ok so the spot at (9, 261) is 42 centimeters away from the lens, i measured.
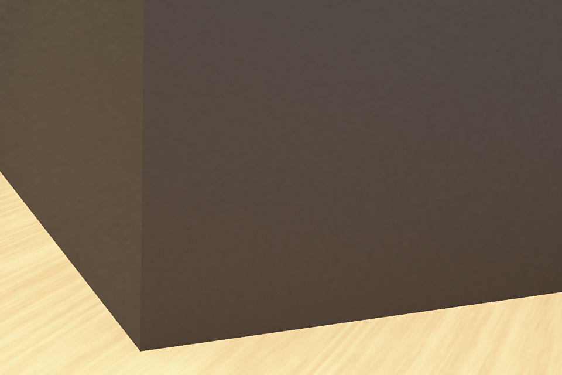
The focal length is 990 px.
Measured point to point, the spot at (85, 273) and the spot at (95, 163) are 5.1 centimeters apart.
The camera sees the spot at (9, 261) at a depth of 42 centimeters.
